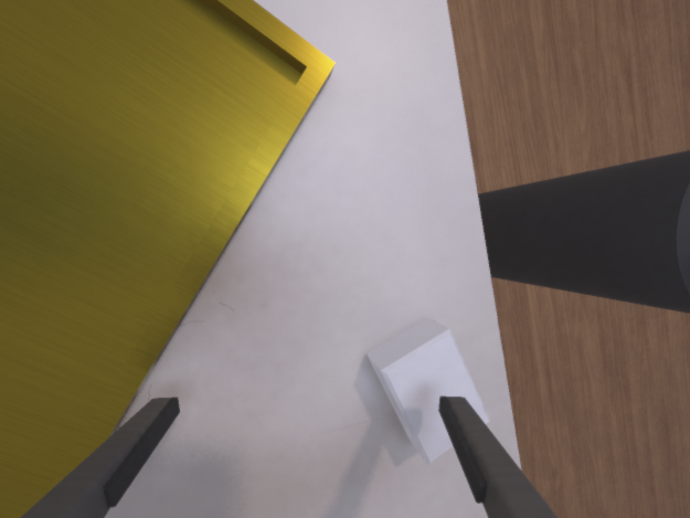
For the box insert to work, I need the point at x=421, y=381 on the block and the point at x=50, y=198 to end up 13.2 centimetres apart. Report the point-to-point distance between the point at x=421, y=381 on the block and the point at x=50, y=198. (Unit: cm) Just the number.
14
